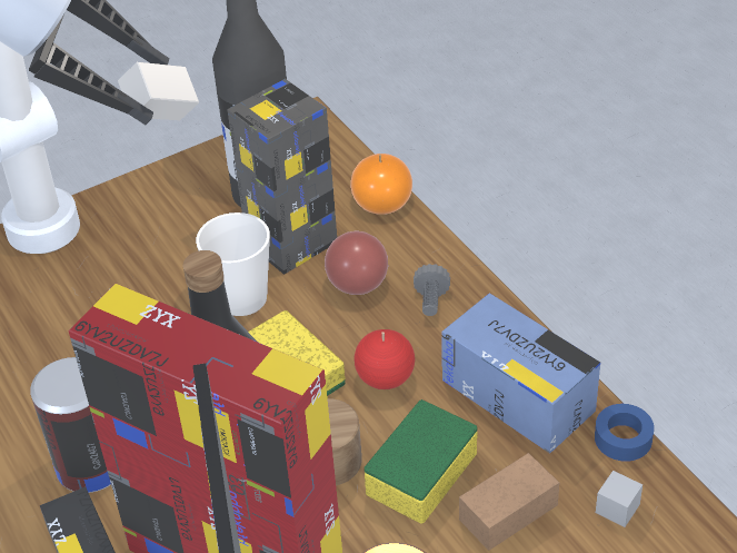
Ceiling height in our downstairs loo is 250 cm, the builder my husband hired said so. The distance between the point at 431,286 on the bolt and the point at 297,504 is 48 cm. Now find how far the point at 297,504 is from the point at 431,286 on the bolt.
48 cm

